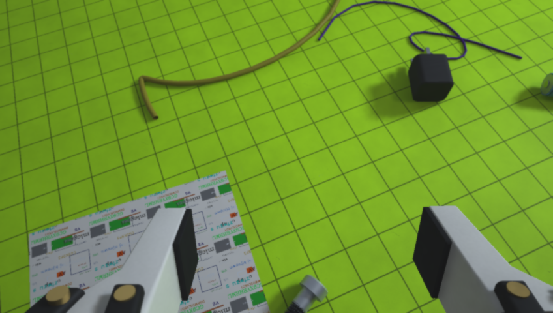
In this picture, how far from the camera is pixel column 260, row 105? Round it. Roughly 17 in.
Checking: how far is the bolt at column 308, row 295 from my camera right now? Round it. Depth: 13 in.
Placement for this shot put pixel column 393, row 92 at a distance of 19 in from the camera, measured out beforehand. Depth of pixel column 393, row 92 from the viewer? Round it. That's given as 19 in.
